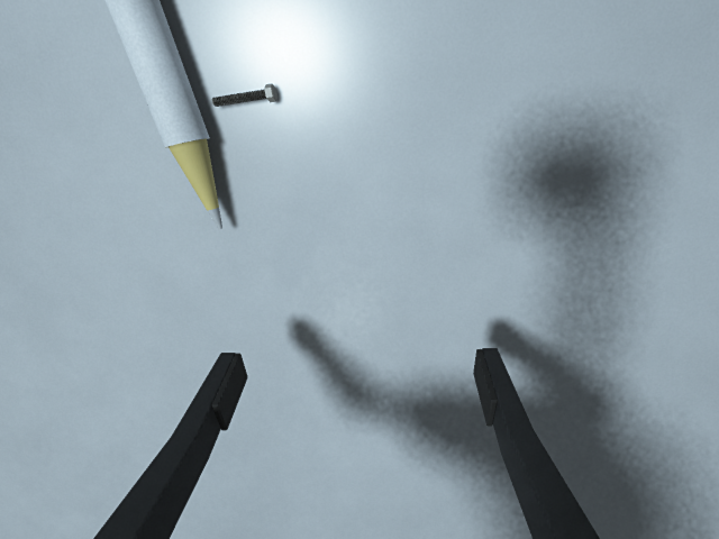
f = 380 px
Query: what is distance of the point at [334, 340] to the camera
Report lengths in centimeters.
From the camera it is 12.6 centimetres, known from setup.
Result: 12.6
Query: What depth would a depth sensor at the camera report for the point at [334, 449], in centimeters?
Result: 14.4
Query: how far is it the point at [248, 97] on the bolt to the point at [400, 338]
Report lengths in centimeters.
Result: 8.1
